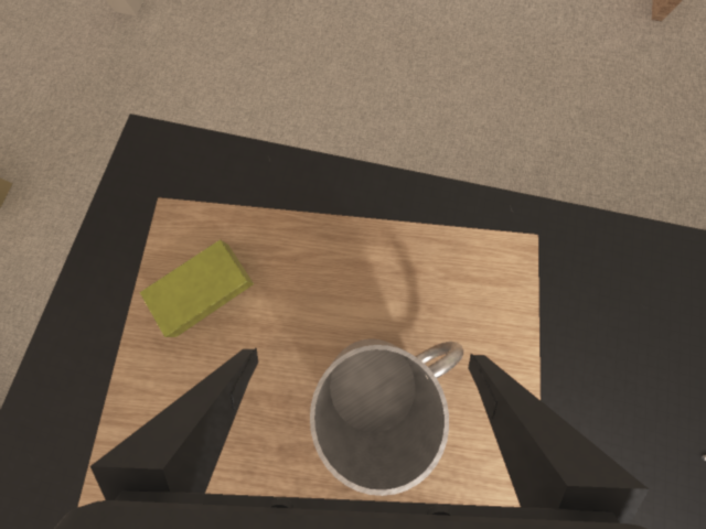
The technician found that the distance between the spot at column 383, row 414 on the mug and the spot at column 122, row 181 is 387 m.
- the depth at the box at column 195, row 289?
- About 299 millimeters.
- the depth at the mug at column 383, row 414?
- About 288 millimeters.
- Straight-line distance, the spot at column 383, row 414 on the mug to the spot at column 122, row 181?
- It looks closer to 387 millimeters, so I'd double-check that 387 m.
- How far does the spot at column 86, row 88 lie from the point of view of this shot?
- About 1367 millimeters.
